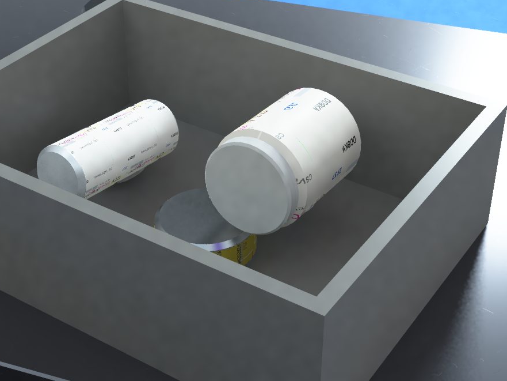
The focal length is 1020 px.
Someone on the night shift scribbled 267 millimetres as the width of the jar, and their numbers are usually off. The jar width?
82 millimetres
